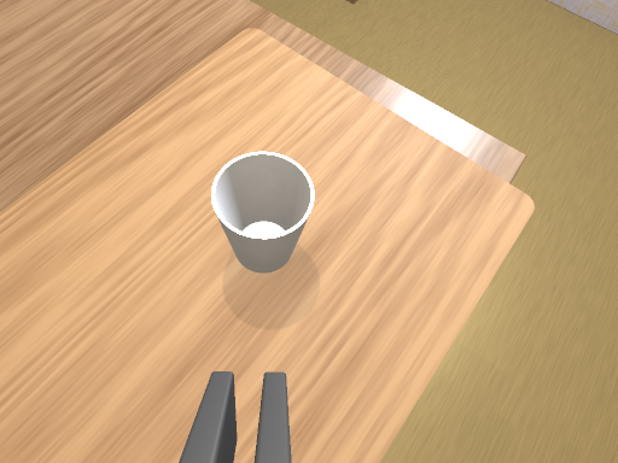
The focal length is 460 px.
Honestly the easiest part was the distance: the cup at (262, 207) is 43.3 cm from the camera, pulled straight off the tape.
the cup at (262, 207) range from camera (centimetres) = 43.3
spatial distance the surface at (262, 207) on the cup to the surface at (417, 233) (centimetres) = 15.8
